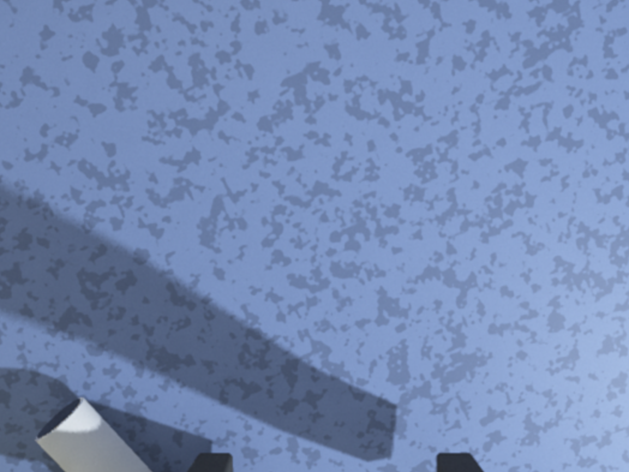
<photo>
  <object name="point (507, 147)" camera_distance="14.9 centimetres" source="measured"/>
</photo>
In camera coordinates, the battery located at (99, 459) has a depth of 13.8 centimetres.
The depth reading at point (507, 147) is 14.9 centimetres.
